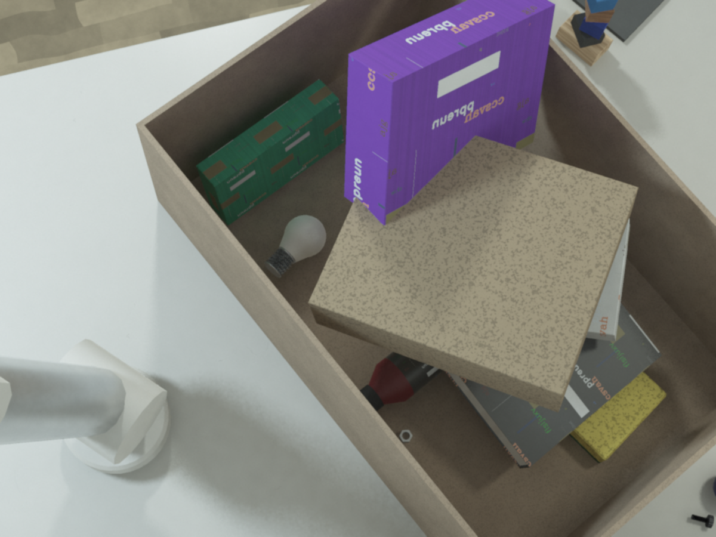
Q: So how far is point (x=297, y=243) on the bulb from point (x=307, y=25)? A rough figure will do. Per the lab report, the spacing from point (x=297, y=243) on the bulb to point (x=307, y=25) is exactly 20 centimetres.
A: 20 centimetres
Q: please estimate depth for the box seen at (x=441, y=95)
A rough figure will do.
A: 91 centimetres
